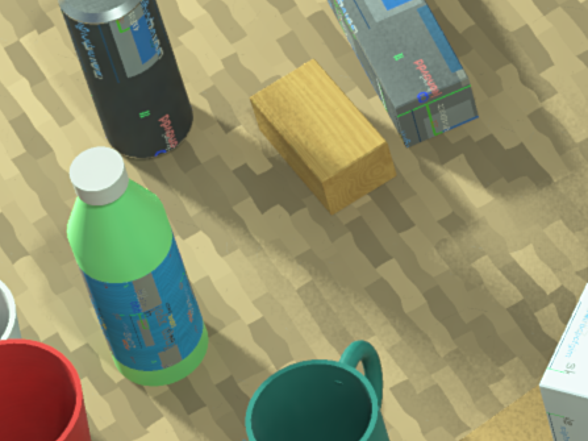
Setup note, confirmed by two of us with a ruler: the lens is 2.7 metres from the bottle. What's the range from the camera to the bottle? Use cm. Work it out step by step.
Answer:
Depth = 270.0 cm (from the question)
No estimate is needed, so the answer is 270.0 cm.
